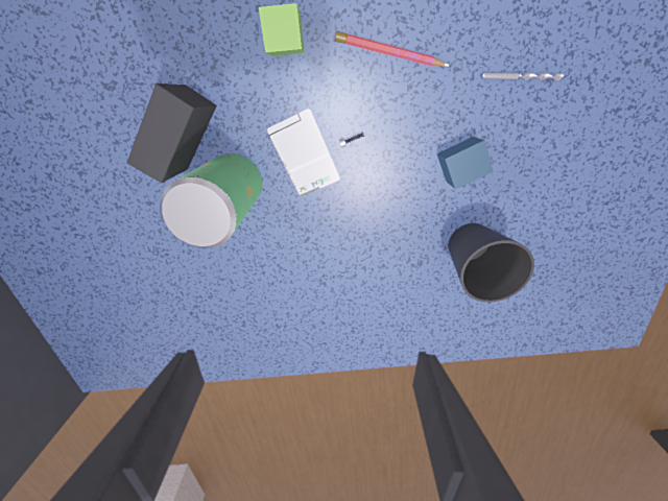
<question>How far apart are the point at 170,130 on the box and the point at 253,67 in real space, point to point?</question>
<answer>approx. 11 centimeters</answer>
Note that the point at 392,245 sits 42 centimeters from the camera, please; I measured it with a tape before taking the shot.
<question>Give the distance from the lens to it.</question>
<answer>42 centimeters</answer>
